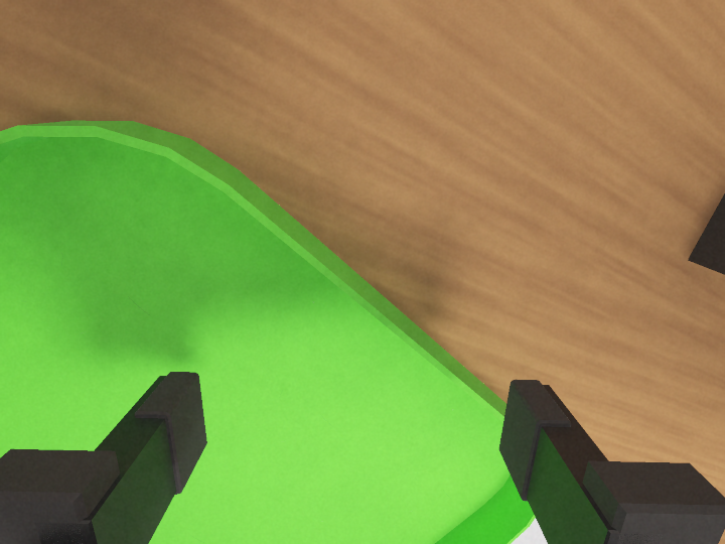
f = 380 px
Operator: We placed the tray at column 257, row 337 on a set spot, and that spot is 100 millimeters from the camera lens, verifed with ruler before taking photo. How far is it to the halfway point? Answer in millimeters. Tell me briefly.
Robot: It works out to 50 millimeters.
